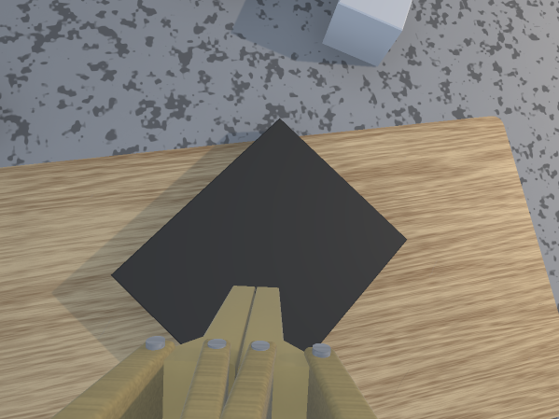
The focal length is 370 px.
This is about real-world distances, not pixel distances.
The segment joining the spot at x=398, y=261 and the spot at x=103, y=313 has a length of 19.3 cm.
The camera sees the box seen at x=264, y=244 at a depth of 22.7 cm.
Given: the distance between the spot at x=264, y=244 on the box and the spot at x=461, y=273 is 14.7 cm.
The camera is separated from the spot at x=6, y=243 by 23.2 cm.
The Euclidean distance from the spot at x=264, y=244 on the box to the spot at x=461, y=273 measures 14.7 cm.
